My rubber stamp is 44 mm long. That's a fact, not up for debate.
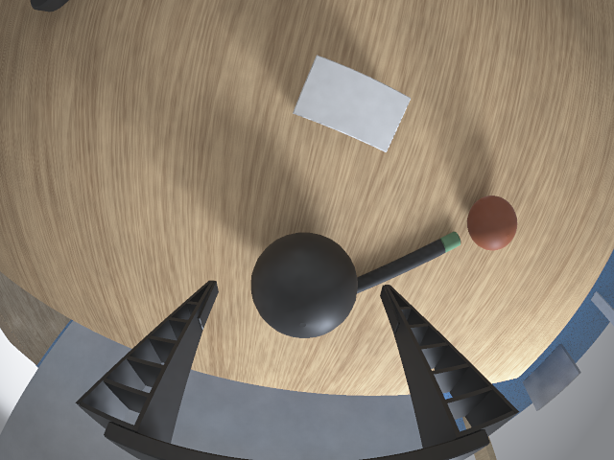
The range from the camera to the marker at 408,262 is 175 mm.
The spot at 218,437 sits 395 mm from the camera.
